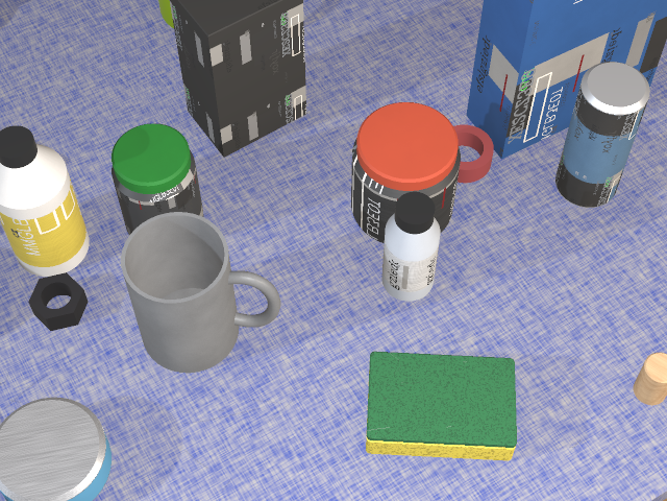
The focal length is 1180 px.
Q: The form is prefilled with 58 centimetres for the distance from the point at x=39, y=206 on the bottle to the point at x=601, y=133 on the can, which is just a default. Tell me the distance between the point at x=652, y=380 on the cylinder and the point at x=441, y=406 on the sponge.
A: 15.9 centimetres
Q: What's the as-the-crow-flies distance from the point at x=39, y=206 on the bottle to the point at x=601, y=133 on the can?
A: 43.8 centimetres
